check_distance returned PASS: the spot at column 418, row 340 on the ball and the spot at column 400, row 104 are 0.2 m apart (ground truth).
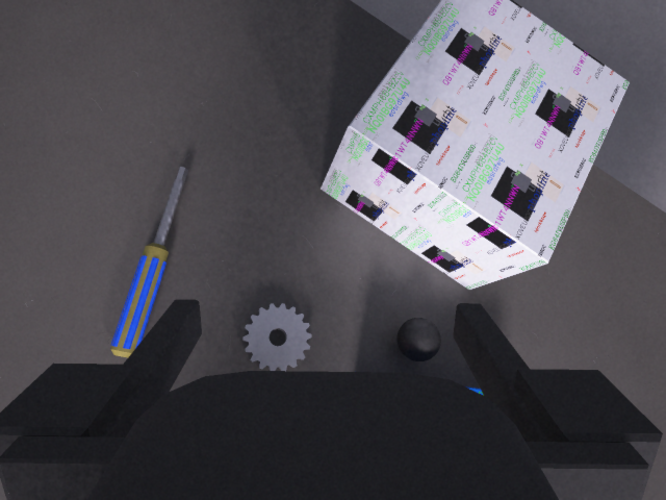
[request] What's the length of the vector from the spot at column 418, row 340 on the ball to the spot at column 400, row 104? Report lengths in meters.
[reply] 0.2 m
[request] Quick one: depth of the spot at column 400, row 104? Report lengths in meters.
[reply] 0.34 m
